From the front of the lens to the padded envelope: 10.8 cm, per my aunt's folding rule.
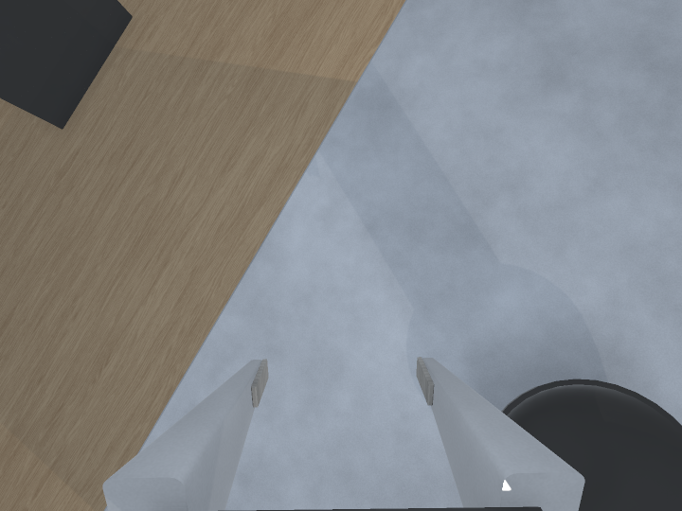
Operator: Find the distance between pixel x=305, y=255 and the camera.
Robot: Estimated at 23.7 cm.
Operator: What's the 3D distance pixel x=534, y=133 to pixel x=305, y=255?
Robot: It comes to 19.2 cm.
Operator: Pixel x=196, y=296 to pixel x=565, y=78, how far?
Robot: Close to 99.6 cm.
